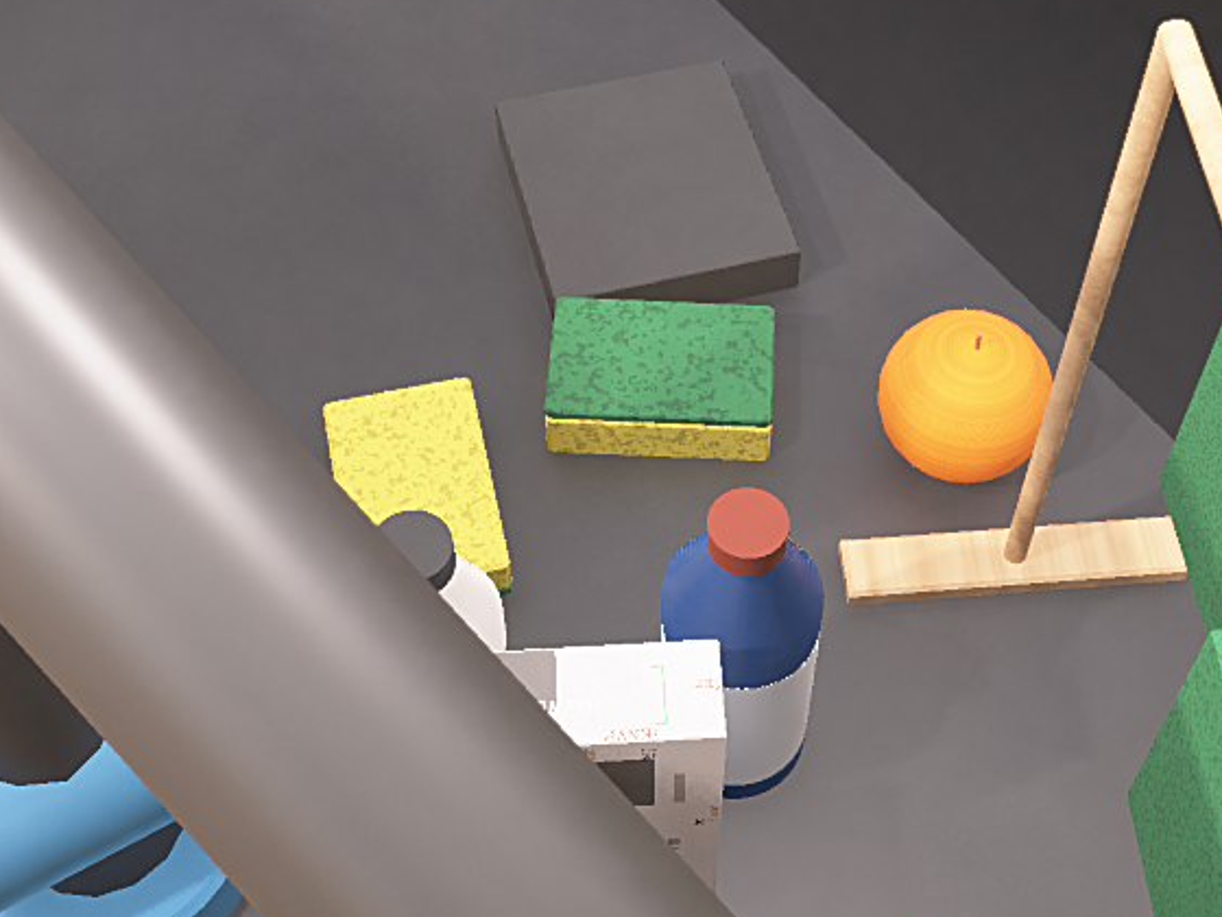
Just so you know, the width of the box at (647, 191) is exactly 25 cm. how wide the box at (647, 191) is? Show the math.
Physical span: about 25.0 cm (from the question)
There's nothing to calculate: the width is 25.0 cm.
